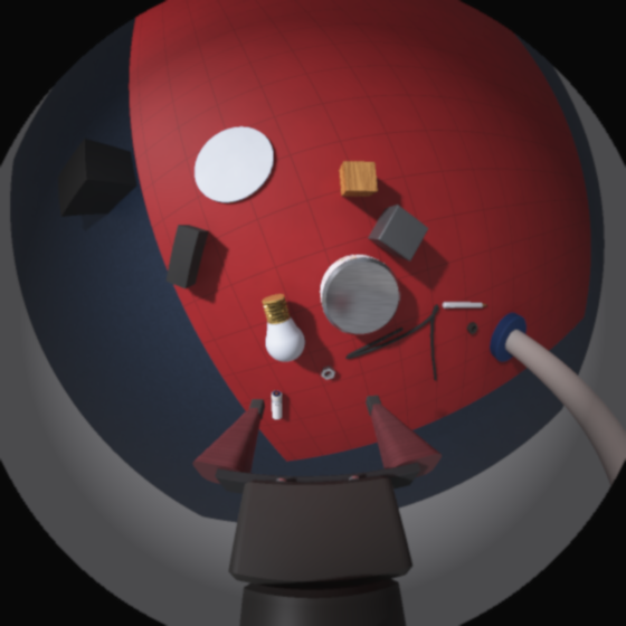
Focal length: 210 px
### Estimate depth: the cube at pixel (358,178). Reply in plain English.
It's roughly 0.174 m from the lens.

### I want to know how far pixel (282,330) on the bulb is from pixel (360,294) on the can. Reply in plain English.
Close to 0.088 m.

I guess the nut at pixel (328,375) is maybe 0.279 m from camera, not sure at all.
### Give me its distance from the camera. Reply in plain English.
Roughly 0.284 m from the viewpoint.

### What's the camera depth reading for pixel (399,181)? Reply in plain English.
0.199 m or so.

